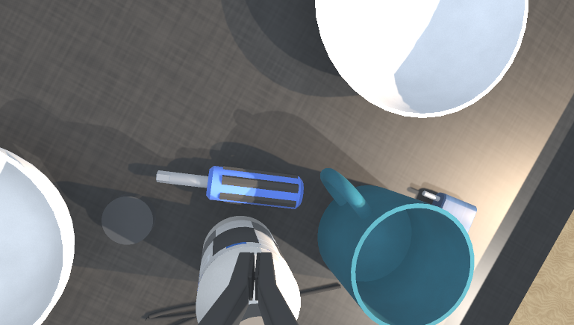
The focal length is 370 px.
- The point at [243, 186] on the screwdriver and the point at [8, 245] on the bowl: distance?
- Approximately 7.1 inches.
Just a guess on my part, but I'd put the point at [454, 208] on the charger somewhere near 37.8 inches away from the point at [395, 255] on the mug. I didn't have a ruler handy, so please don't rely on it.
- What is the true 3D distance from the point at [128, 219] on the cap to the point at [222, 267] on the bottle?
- Approximately 4.3 inches.
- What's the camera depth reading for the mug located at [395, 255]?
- Approximately 12.9 inches.
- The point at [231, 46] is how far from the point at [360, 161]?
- Approximately 5.5 inches.
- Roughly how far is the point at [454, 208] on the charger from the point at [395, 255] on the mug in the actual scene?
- Approximately 2.5 inches.
